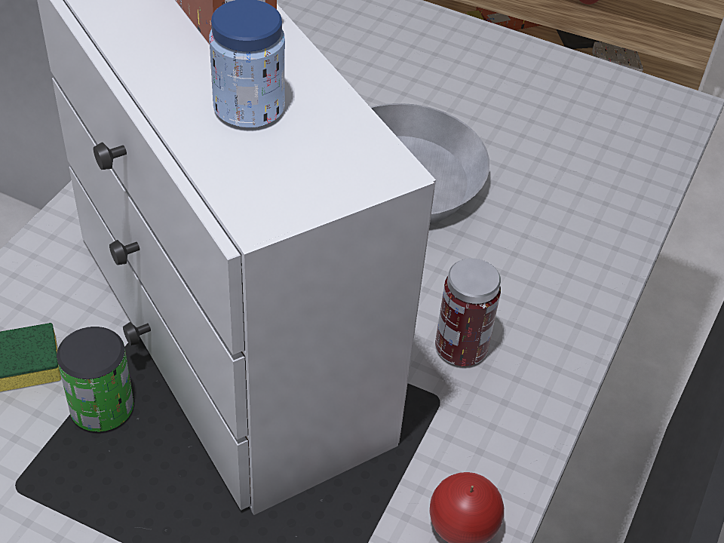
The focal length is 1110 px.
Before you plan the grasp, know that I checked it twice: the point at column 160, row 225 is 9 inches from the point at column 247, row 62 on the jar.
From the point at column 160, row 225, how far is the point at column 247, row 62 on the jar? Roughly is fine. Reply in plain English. I'll go with the given 9 inches.
